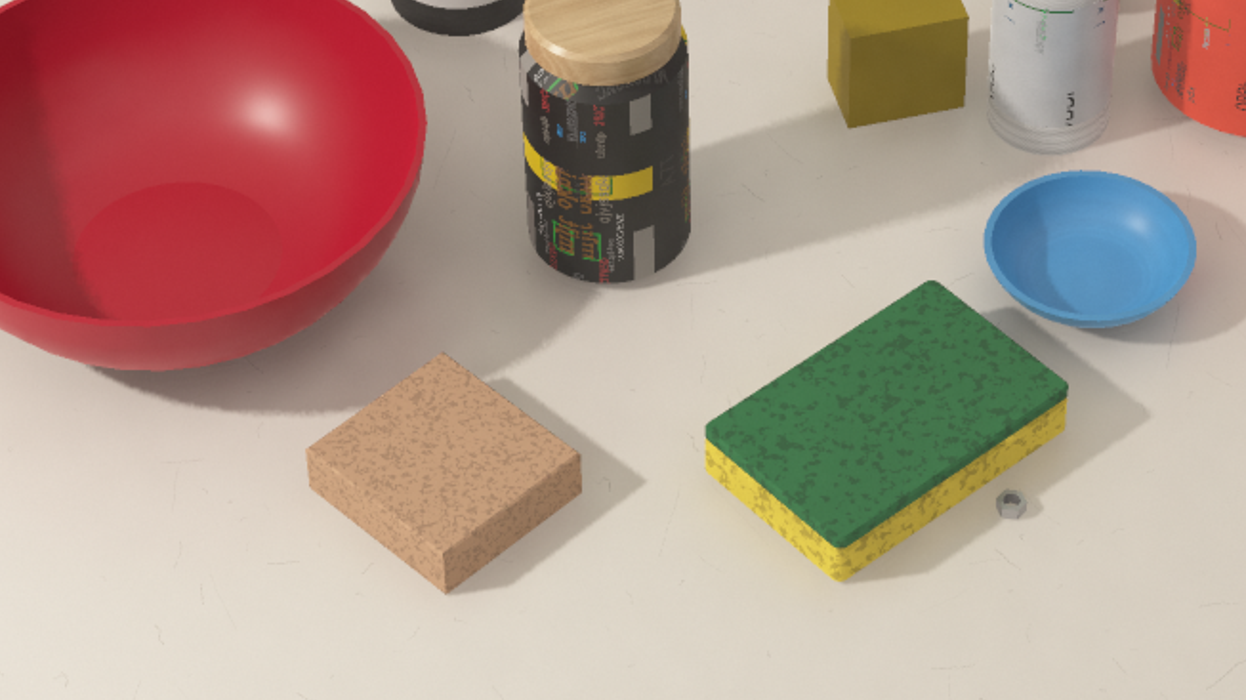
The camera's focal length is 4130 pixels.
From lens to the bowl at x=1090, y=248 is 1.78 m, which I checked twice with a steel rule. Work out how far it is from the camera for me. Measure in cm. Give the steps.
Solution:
Distance from the camera = 178.0 cm, as given
So the depth is 178.0 cm.
